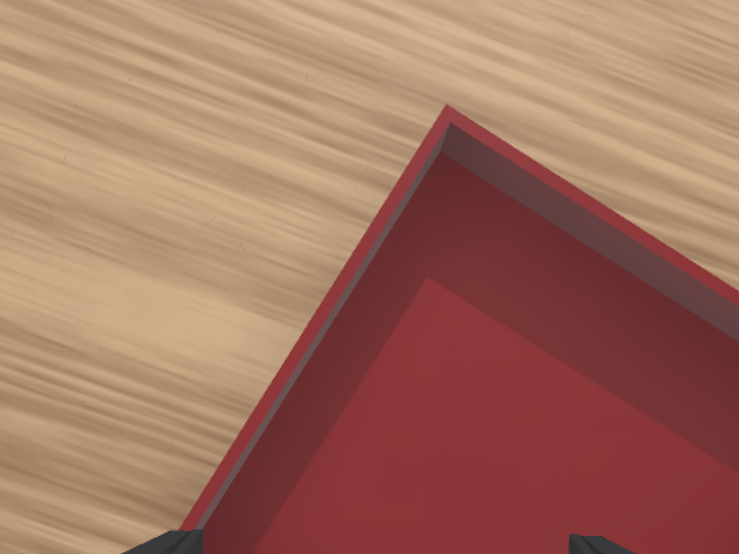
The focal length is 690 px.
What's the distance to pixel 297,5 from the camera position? 279 millimeters.
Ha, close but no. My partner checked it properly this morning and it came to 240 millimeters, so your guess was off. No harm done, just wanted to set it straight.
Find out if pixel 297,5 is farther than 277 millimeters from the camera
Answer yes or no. No.
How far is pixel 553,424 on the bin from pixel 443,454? 39 millimeters.
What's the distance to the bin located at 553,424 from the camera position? 233 millimeters.
